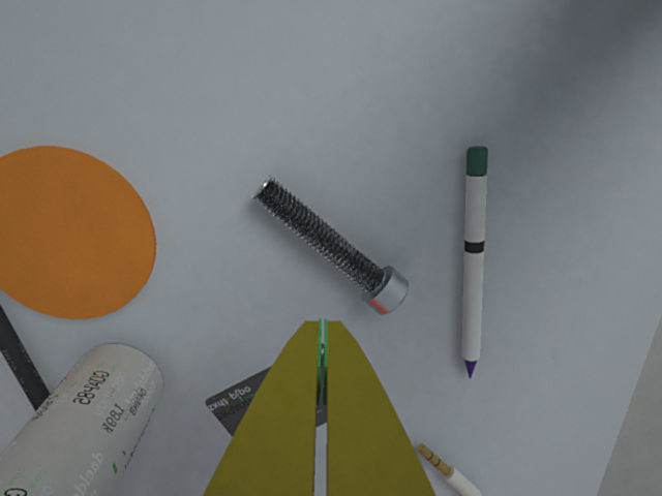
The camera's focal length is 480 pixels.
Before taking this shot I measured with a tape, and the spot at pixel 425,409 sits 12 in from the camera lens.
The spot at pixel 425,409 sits 12 in from the camera.
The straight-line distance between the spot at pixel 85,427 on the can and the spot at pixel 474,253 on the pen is 8 in.
